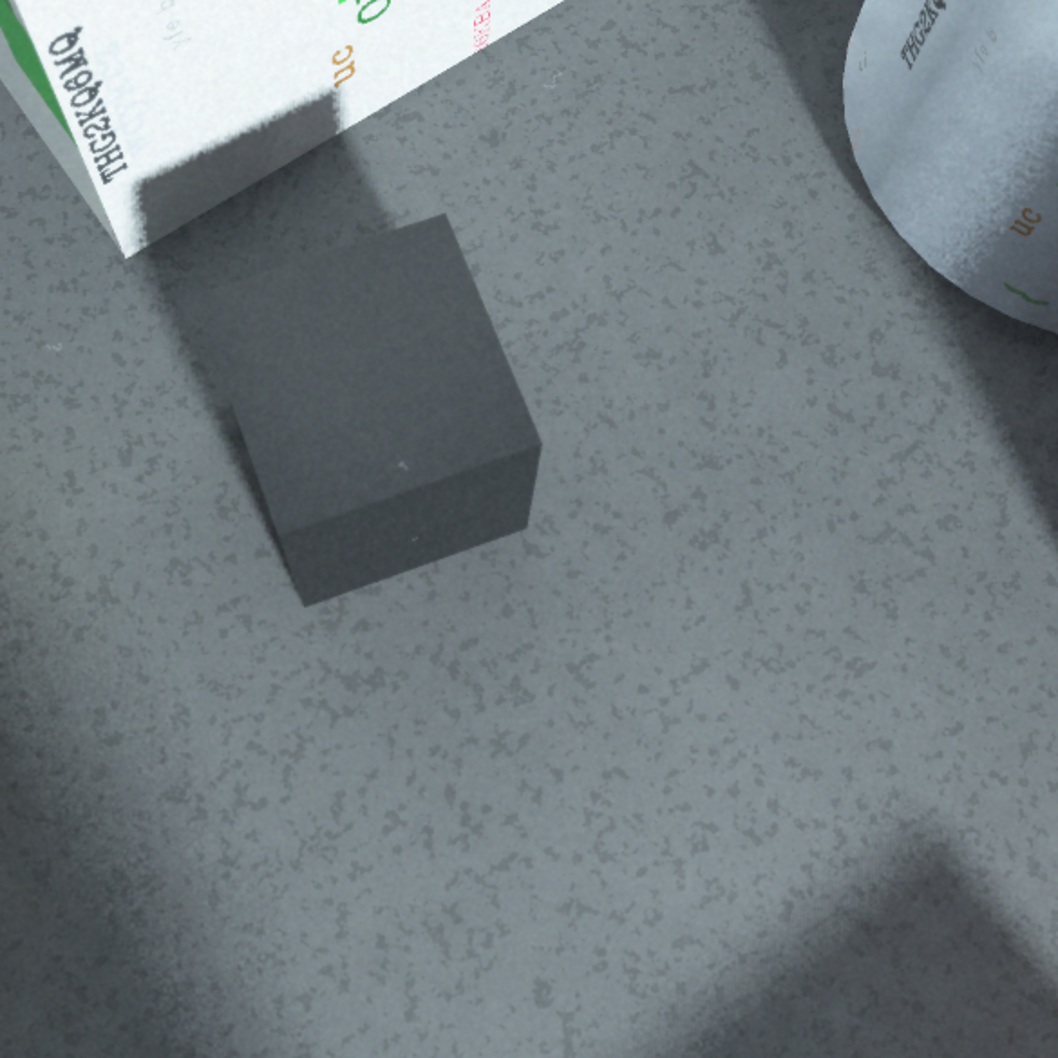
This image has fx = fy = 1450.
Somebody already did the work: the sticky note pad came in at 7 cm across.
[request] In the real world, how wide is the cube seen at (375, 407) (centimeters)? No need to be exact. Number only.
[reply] 4
